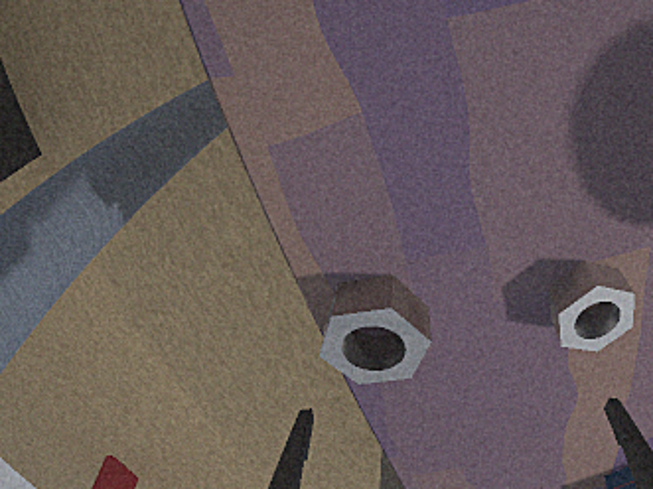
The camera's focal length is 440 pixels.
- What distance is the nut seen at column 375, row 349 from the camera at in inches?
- The depth of the nut seen at column 375, row 349 is 7.1 inches.
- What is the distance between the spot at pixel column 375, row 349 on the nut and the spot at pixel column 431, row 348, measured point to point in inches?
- Going straight from the spot at pixel column 375, row 349 on the nut to the spot at pixel column 431, row 348 covers 1 inch.
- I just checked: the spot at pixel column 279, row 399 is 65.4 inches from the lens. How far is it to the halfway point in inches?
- It works out to 32.7 inches.
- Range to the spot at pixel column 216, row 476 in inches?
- The camera sees the spot at pixel column 216, row 476 at a depth of 84.9 inches.
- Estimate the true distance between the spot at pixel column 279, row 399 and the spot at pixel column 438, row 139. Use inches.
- The spot at pixel column 279, row 399 and the spot at pixel column 438, row 139 are 65.7 inches apart.
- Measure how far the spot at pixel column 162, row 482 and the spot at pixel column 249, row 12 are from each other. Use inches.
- Taking depth into account, the spot at pixel column 162, row 482 and the spot at pixel column 249, row 12 are 113.9 inches apart.
